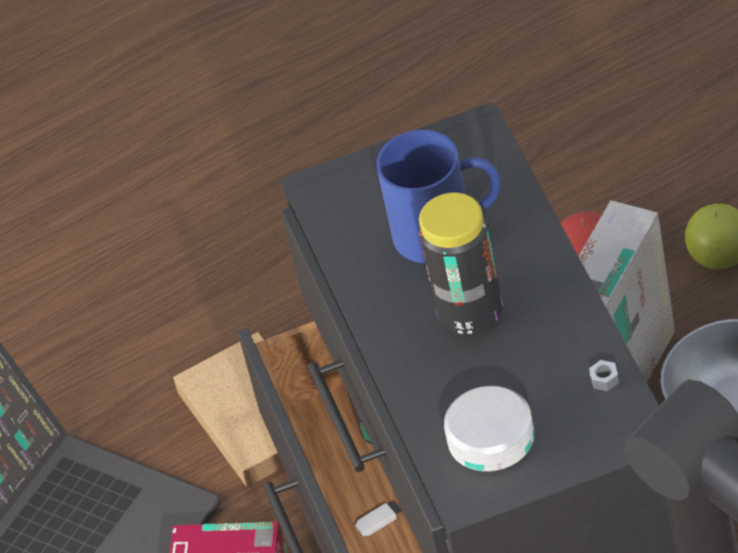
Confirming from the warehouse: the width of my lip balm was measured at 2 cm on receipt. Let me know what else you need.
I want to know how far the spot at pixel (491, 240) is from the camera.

Approximately 404 cm.

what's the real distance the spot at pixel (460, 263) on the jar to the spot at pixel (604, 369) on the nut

Approximately 18 cm.

